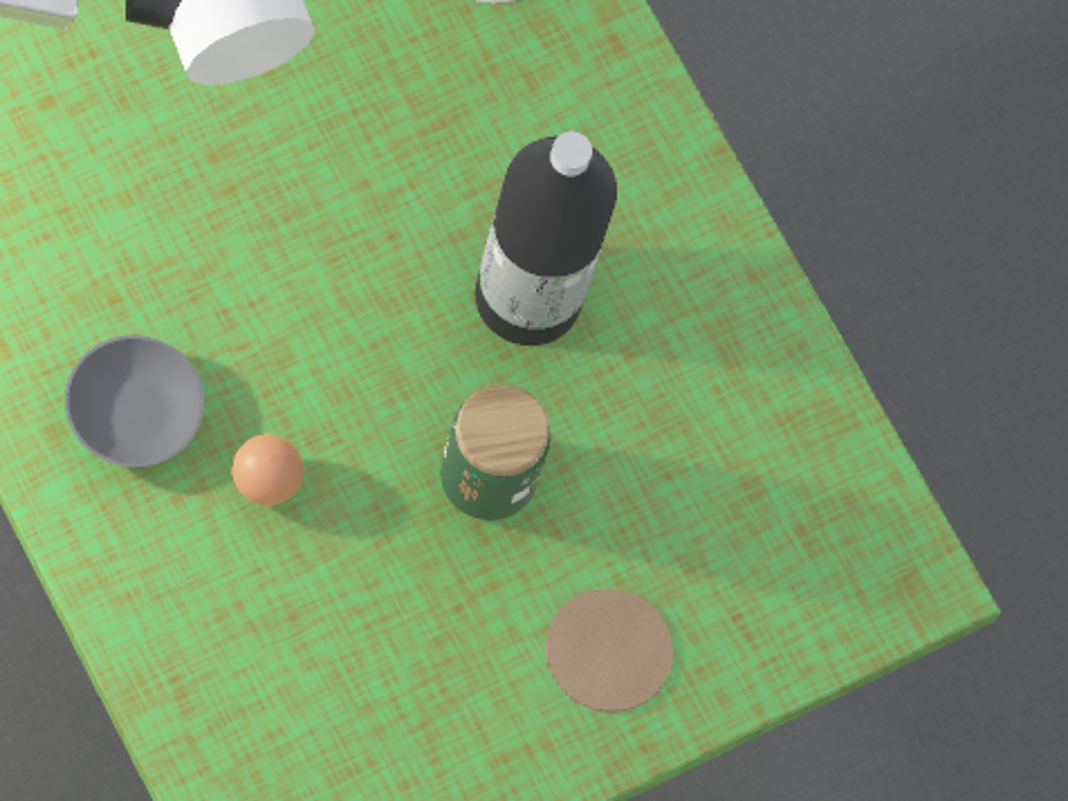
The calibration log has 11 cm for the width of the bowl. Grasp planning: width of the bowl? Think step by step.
Physical size: about 11.0 cm (as stated)
There's nothing to calculate: the width is 11.0 cm.
